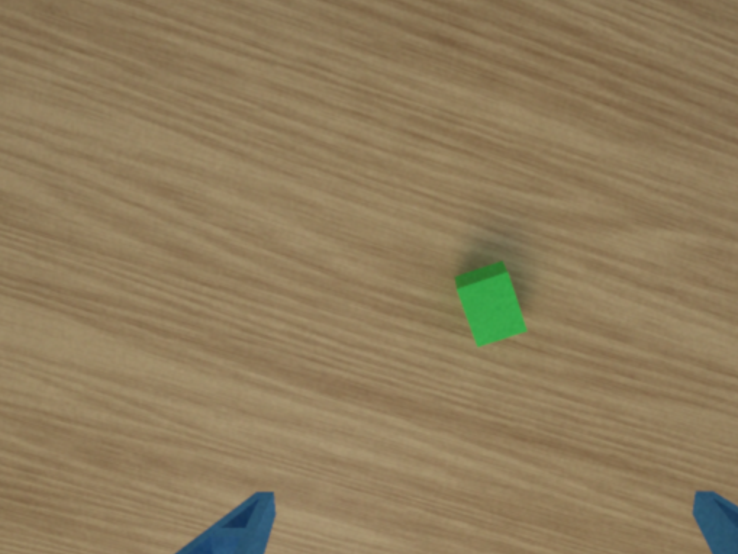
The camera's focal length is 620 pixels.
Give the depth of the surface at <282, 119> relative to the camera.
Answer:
200 millimetres.
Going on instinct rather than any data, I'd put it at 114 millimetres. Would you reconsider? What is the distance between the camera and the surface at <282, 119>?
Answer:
200 millimetres.
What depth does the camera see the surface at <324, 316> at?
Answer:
219 millimetres.
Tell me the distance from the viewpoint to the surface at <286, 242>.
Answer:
212 millimetres.
